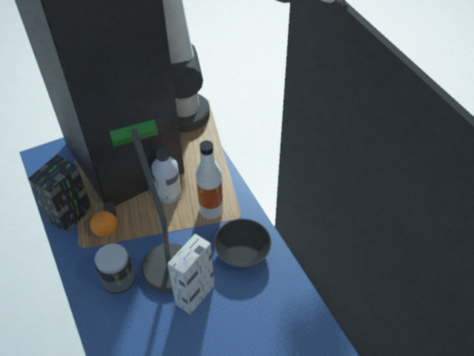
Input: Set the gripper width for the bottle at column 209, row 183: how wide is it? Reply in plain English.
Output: About 5.7 centimeters across.
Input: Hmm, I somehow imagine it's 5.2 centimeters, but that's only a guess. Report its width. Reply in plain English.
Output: Close to 5.7 centimeters.
